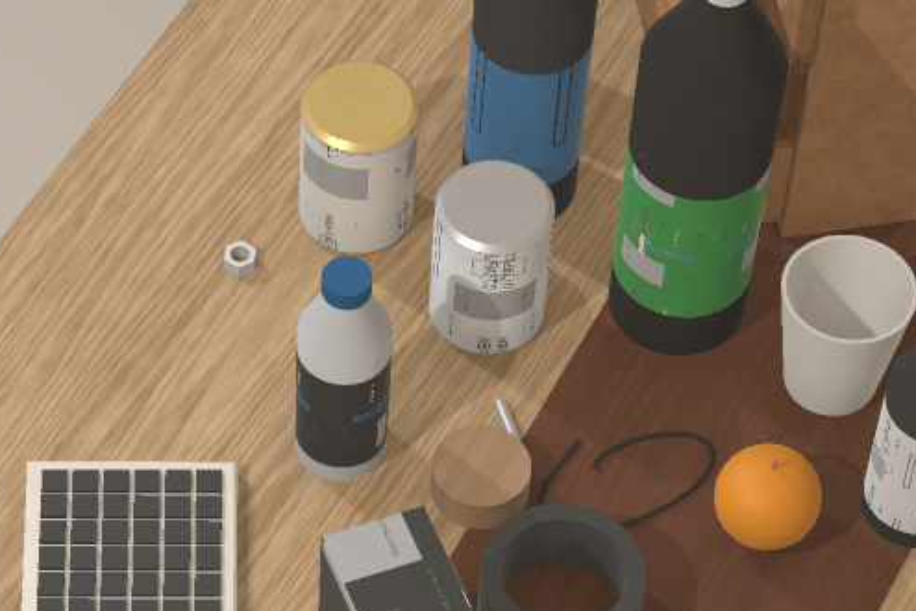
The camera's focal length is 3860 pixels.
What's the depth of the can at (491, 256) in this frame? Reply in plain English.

The depth of the can at (491, 256) is 2.36 m.

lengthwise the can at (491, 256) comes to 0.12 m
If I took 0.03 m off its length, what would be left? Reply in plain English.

That comes to 0.09 m.

